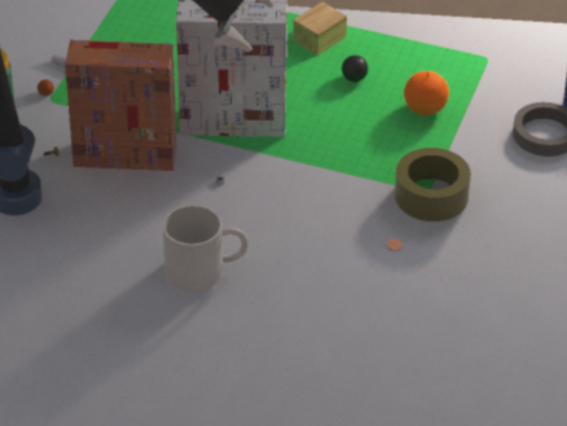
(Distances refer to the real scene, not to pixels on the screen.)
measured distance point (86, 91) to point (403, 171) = 0.5 m.
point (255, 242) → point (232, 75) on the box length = 0.3 m.
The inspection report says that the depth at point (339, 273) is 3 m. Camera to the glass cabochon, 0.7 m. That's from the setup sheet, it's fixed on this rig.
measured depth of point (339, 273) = 3 m.
